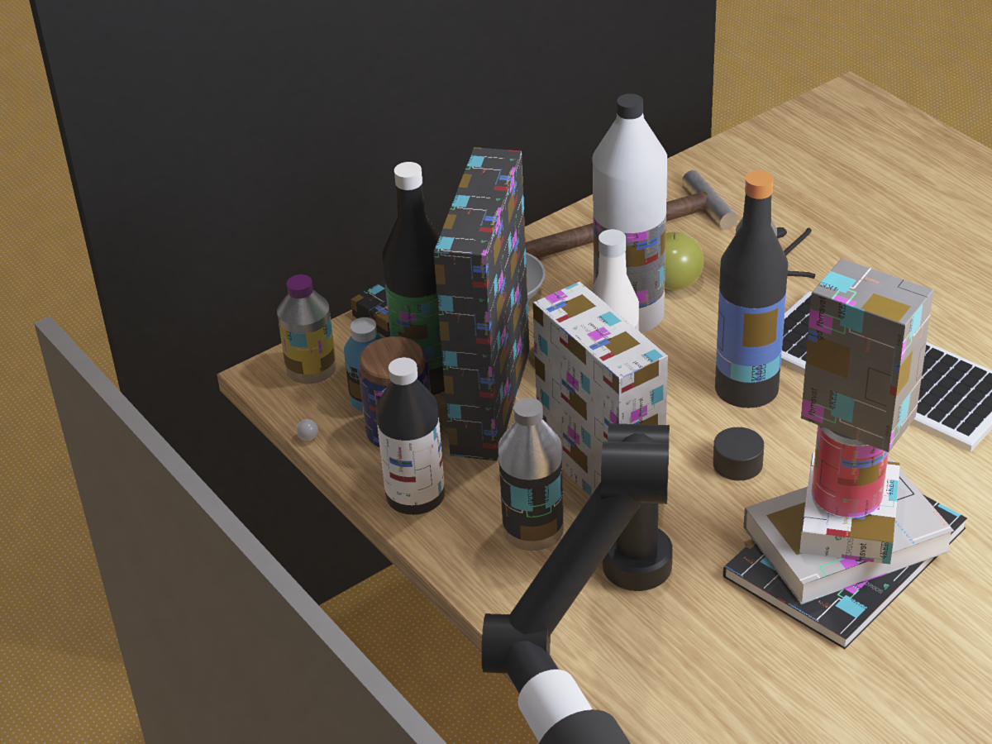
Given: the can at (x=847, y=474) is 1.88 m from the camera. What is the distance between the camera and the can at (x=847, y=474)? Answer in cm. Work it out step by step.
Depth ≈ 188.0 cm (from the question)
There's nothing to calculate: the depth is 188.0 cm.
